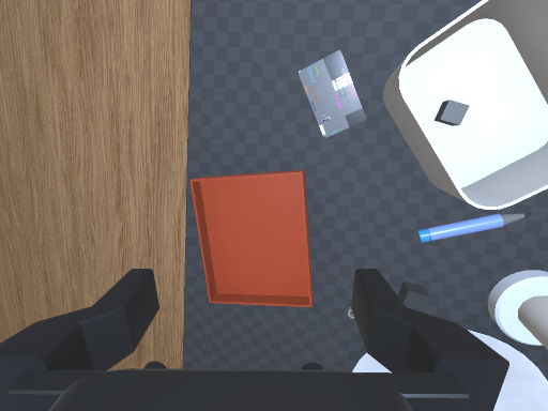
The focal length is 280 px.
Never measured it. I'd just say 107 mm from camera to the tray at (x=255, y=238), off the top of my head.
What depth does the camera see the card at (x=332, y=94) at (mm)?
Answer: 338 mm
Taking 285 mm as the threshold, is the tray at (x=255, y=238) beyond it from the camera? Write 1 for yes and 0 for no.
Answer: 1
